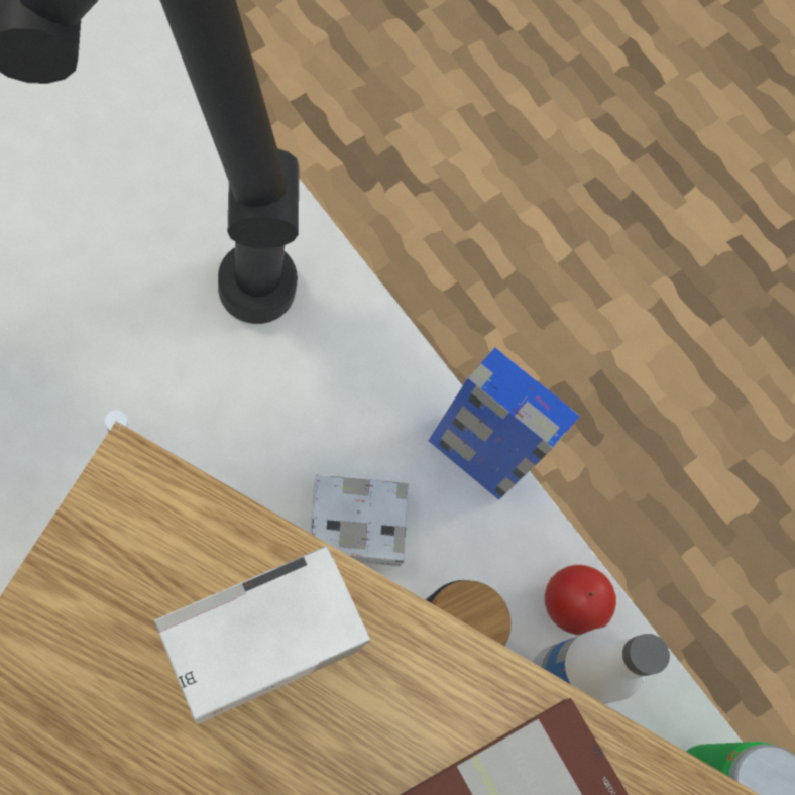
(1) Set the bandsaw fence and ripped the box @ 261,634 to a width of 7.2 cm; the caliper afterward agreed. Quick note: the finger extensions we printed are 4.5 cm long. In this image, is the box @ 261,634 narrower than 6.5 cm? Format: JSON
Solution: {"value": false}
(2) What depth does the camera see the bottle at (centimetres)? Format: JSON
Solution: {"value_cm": 104.8}
